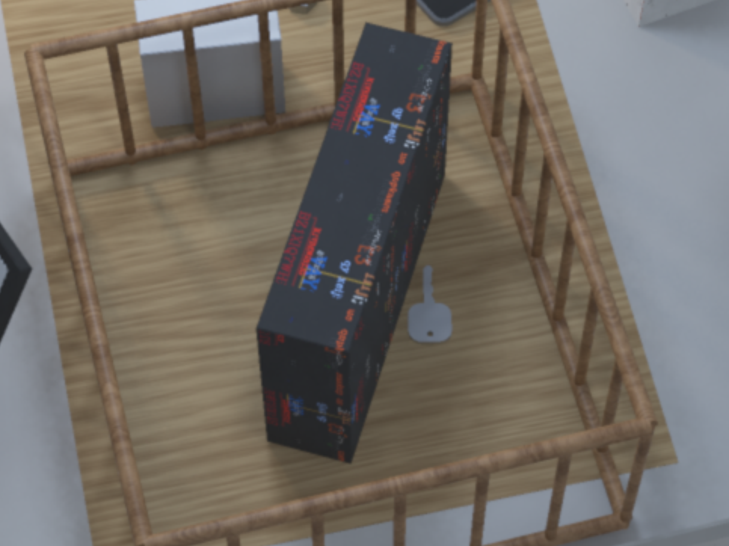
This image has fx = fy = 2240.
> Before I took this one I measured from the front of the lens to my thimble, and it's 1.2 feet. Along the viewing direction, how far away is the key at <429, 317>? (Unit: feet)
Roughly 4.7 feet.
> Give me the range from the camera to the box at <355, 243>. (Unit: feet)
Roughly 4.2 feet.
